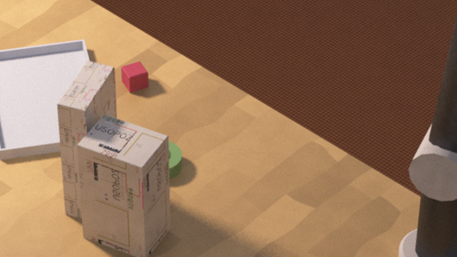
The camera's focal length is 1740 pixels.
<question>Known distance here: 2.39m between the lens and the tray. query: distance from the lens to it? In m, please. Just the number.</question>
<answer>2.39</answer>
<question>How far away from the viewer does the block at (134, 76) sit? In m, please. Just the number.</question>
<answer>2.38</answer>
